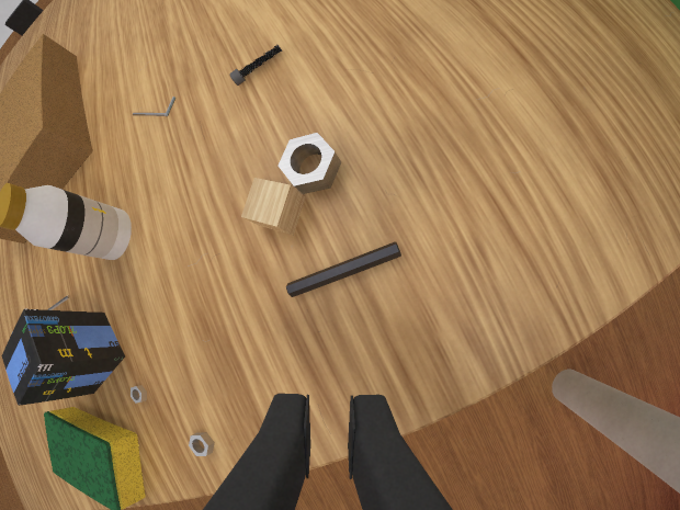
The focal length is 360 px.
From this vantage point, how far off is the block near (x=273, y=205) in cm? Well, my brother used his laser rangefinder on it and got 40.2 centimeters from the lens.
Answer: 40.2 centimeters.
